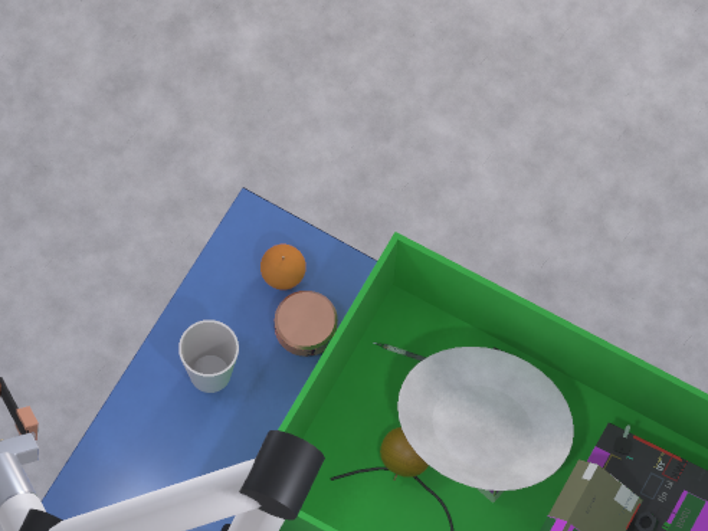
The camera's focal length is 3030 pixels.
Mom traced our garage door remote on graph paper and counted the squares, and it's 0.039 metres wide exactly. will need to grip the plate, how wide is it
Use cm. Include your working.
Depth ≈ 390.7 cm
Opposite edges: (400, 390), (571, 447)
Span in pixels = √((571 − 400)² + (447 − 390)²) = 180 px
True span = depth × span in pixels ÷ focal length = 390.7 × 180 ÷ 3030 = 23.2 cm
